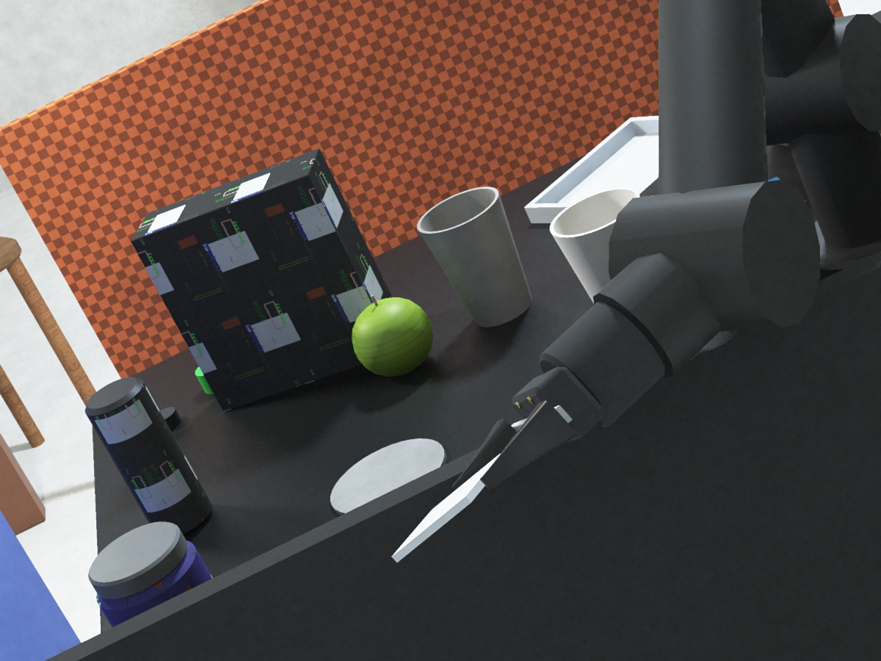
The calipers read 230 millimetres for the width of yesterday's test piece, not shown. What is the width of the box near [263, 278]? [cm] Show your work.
Depth ≈ 176.5 cm
Opposite edges: (177, 326), (362, 236)
Span in the image = √((362 - 177)² + (326 - 236)²) = 206 px
Focal length ≈ 1950 px
True span = depth × span in the image / focal length = 176.5 × 206 / 1950 = 18.6 cm
